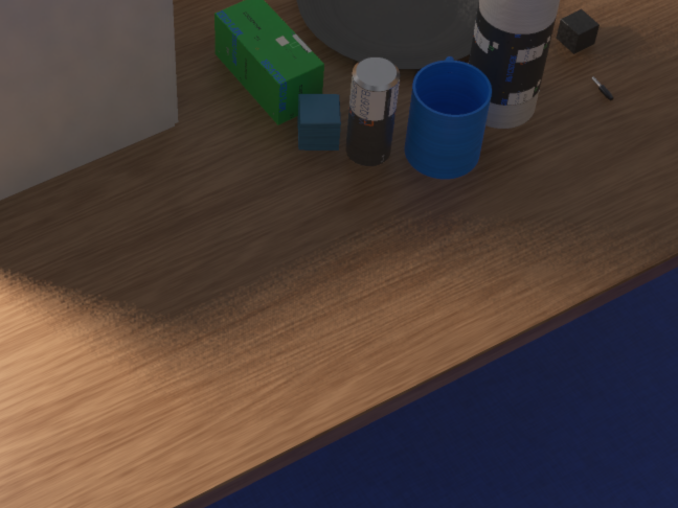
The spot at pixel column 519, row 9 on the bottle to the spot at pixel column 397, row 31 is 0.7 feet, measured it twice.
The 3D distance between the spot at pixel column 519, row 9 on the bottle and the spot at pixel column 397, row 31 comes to 0.7 feet.
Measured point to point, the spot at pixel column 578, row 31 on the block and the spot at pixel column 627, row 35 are 0.2 feet apart.
